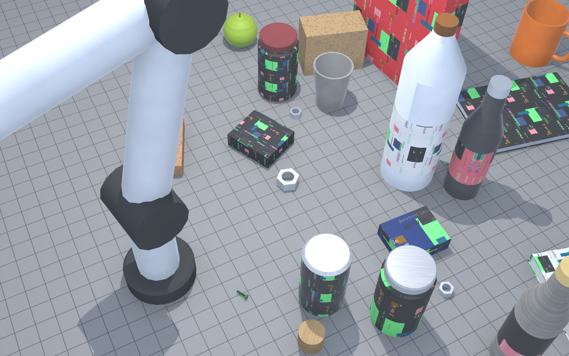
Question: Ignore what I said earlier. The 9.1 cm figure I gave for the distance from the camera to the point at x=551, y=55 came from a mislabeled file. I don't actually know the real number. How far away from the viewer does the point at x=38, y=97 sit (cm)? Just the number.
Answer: 57.9

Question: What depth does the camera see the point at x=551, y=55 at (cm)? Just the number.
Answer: 123.8

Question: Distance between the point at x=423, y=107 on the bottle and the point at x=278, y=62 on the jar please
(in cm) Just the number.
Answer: 29.6

